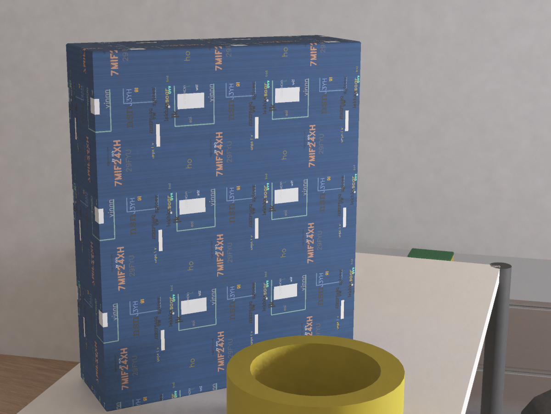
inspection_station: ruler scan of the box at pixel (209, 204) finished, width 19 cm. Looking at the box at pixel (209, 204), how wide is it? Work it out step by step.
Physical size ≈ 19.0 cm (as stated)
There's nothing to calculate: the width is 19.0 cm.
